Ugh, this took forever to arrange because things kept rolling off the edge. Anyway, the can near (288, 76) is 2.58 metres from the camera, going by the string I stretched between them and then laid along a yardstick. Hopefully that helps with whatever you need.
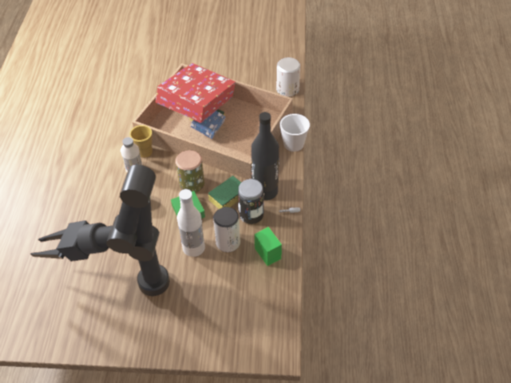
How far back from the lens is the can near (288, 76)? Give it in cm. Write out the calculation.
Depth = 258.0 cm (from the question)
So the depth is 258.0 cm.
